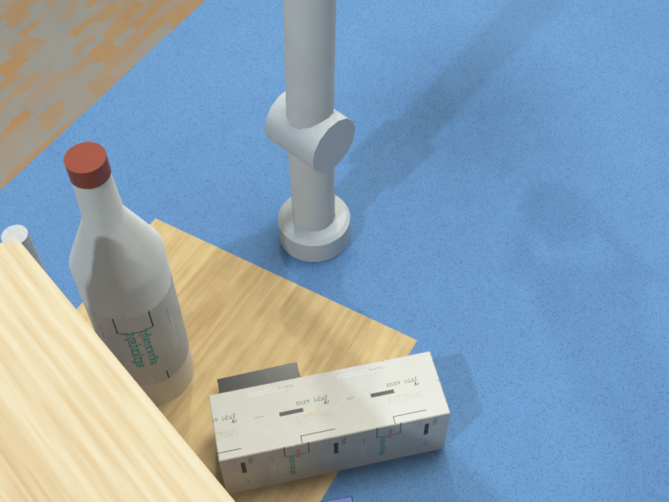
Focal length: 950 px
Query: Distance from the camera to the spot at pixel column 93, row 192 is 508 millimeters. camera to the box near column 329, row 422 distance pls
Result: 599 millimeters from the camera.
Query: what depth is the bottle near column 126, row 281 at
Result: It's 551 millimeters away.
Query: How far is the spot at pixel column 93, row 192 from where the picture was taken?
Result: The stated value is 508 millimeters.
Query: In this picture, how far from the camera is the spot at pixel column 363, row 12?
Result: 917 millimeters from the camera.
